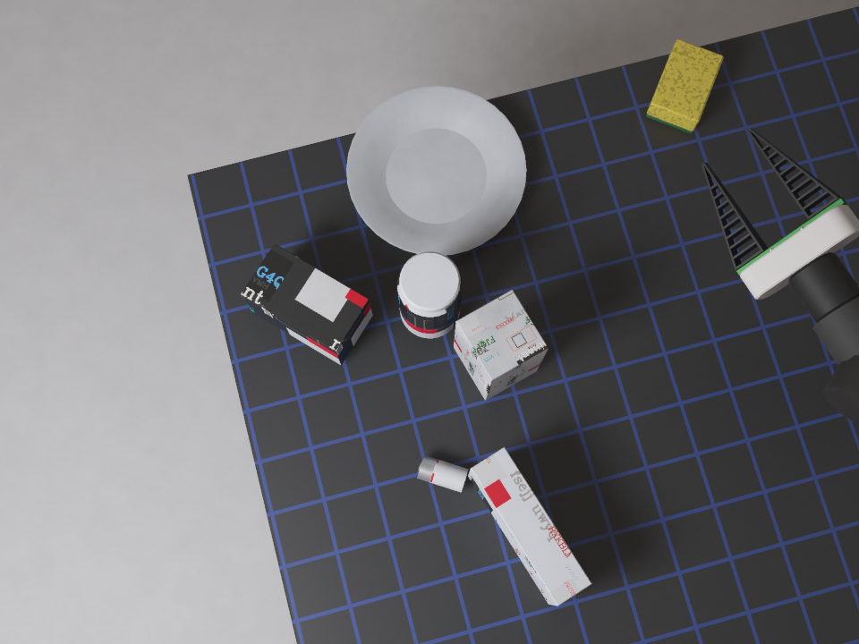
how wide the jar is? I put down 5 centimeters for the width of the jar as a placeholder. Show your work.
Distance from the camera ≈ 113.7 cm
Edges: (398, 294), (461, 294)
Size in pixels = 461 - 398 = 63 px
Focal length ≈ 1130 px
Real size = distance from the camera × size in pixels / focal length = 113.7 × 63 / 1130 = 6.3 cm
